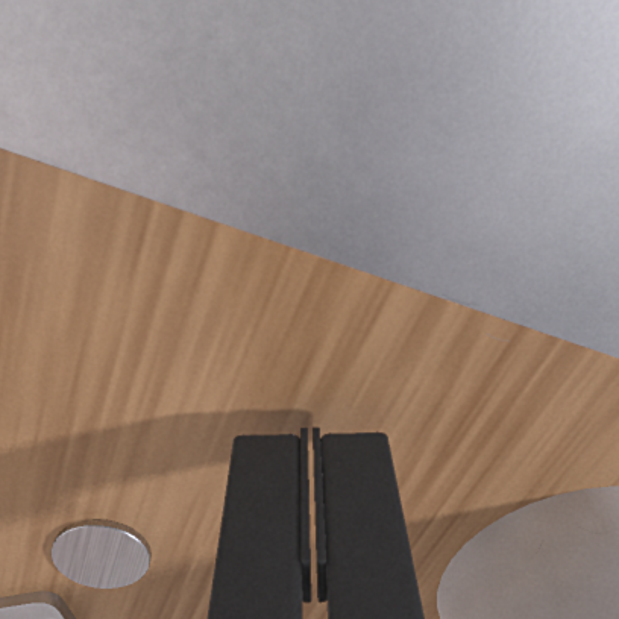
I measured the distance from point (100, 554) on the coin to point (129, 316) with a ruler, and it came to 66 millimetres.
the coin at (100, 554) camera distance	124 millimetres.
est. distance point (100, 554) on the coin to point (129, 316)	66 millimetres.
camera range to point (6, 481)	114 millimetres.
